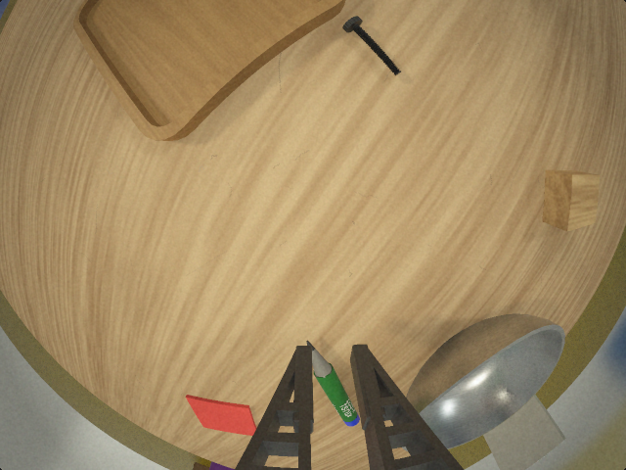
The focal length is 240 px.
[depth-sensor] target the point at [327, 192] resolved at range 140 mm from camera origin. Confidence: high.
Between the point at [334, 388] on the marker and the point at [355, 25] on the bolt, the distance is 255 mm.
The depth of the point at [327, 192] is 140 mm.
